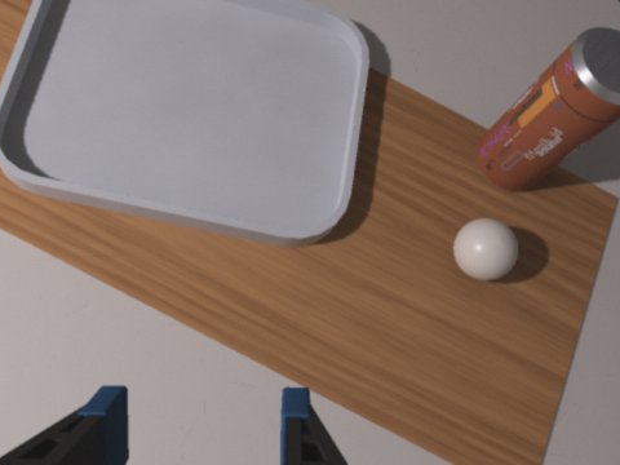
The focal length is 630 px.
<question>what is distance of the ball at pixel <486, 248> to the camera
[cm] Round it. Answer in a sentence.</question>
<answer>The camera is separated from the ball at pixel <486, 248> by 41cm.</answer>
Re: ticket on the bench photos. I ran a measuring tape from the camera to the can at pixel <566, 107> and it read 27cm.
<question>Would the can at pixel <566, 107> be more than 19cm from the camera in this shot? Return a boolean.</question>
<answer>true</answer>
